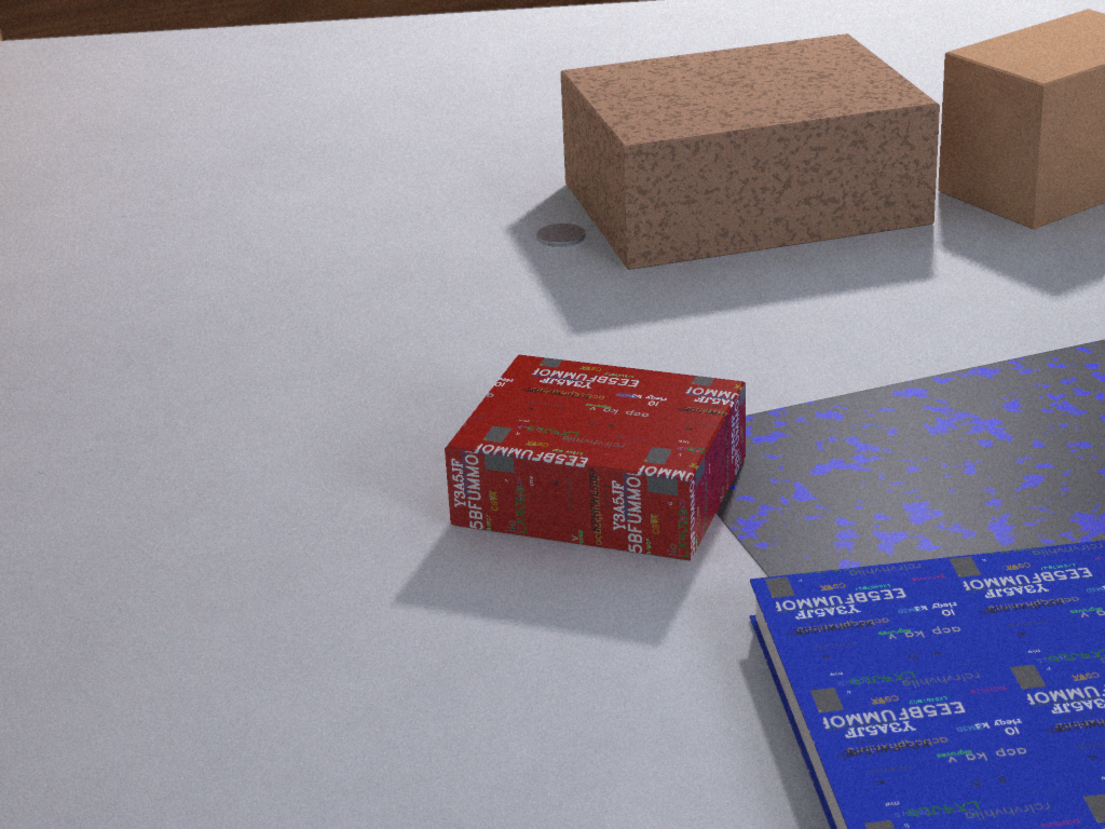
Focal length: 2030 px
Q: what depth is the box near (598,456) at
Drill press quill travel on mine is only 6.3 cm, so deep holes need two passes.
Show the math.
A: Physical size ≈ 9.7 cm
Opposite edges: (452, 439), (736, 473)
Size in pixels = √((736 − 452)² + (473 − 439)²) = 286 px
Depth = focal length × physical size ÷ size in pixels = 2030 × 9.7 ÷ 286 = 68.8 cm
